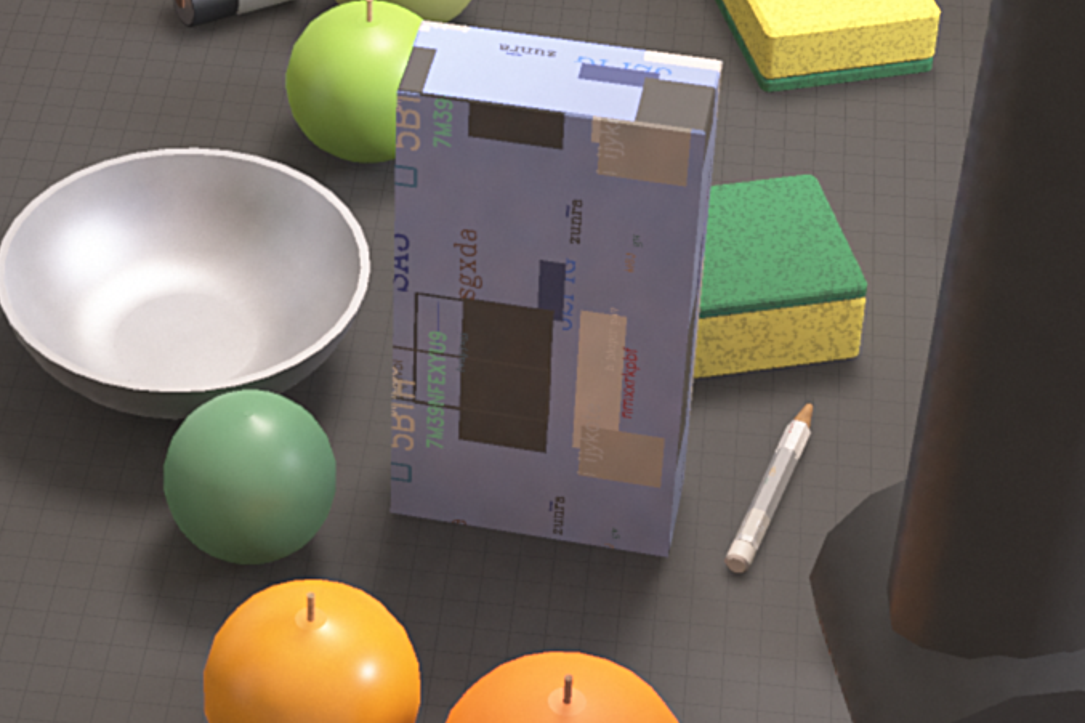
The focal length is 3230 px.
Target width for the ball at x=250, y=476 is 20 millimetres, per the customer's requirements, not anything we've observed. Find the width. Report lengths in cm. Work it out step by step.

Depth ≈ 104.8 cm
Edges: (164, 477), (335, 477)
Size in pixels = 335 − 164 = 171 px
Physical size = depth × size in pixels ÷ focal length = 104.8 × 171 ÷ 3230 = 5.5 cm
